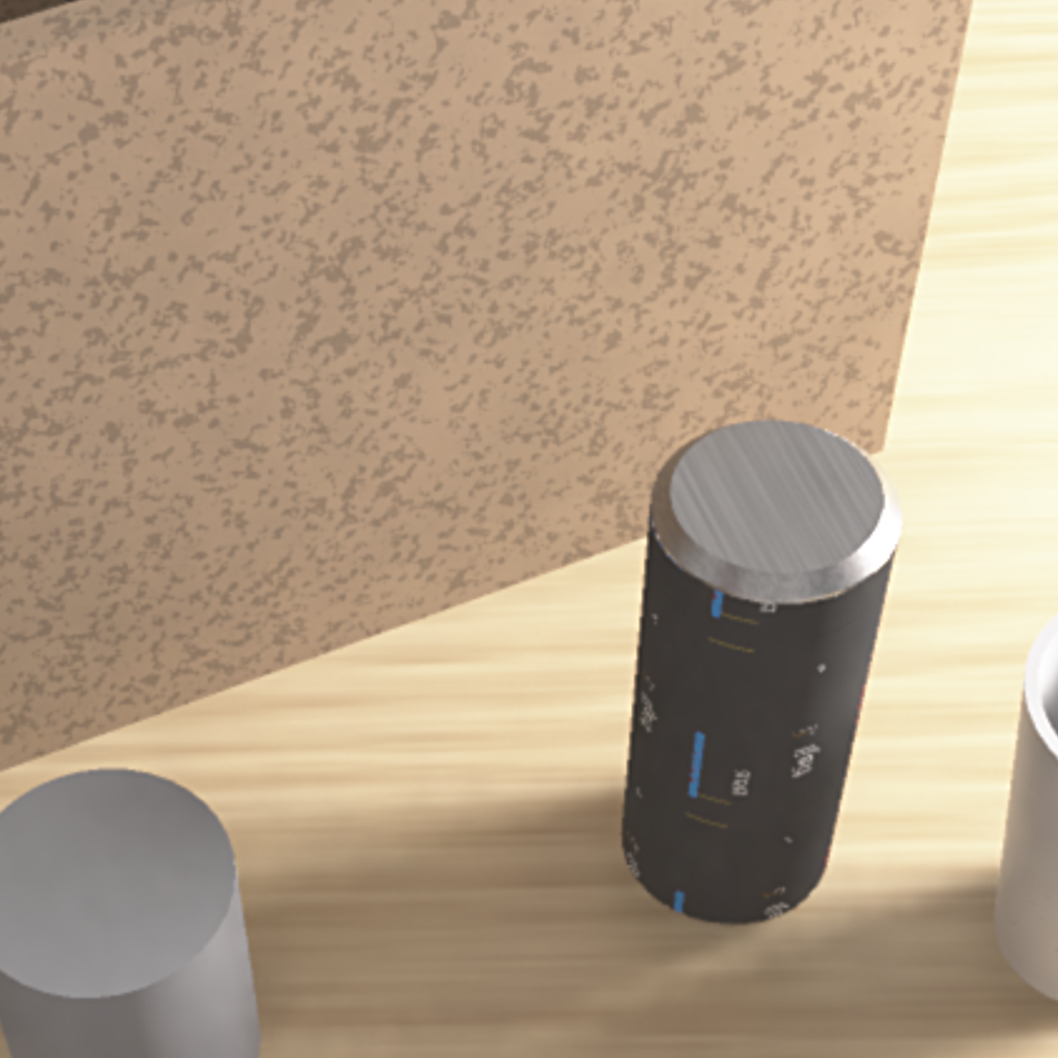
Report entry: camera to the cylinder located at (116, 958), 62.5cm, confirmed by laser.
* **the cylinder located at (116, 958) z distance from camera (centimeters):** 62.5
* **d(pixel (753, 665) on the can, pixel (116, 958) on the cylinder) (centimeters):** 19.2
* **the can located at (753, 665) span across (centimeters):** 6.4
